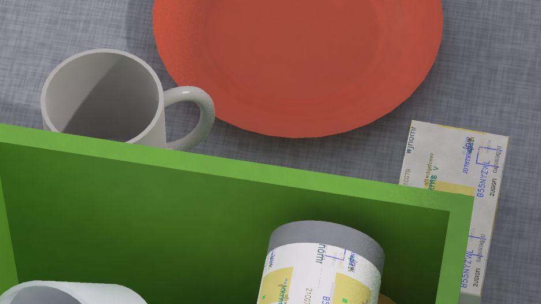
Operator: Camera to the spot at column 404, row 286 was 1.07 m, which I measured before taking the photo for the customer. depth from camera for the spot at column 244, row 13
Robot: 1.26 m.
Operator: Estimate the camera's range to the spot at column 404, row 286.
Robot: 1.07 m.
